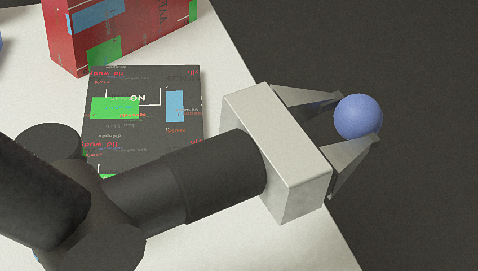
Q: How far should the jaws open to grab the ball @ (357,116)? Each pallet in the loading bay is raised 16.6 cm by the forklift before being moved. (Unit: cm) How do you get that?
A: Distance ≈ 55.6 cm
Opposite edges: (334, 121), (381, 110)
Size in the image = √((381 - 334)² + (121 - 110)²) = 48 px
Focal length ≈ 690 px
Physical size = distance · size in the image / focal length = 55.6 · 48 / 690 = 3.9 cm
